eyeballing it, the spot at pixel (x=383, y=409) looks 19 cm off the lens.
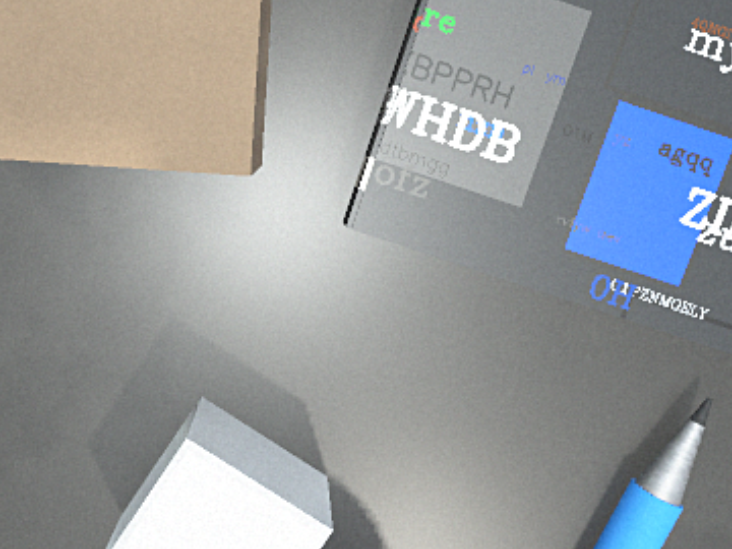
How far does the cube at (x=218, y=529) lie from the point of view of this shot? 16.5 cm.
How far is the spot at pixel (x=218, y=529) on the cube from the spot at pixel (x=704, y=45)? 11.9 cm.
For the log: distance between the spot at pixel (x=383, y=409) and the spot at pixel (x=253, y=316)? 3.2 cm.
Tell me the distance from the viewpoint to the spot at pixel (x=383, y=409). 19.5 cm.
